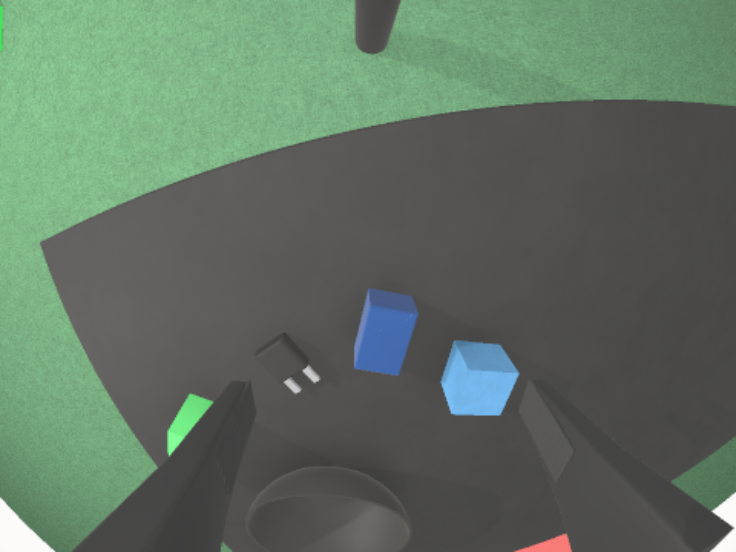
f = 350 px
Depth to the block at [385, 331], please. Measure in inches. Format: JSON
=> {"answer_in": 10.1}
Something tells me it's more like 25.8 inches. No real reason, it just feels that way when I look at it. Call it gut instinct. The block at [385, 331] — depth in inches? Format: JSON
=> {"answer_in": 10.1}
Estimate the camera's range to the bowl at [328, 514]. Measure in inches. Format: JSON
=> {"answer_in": 14.8}
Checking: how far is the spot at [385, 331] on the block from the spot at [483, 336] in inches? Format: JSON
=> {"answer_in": 4}
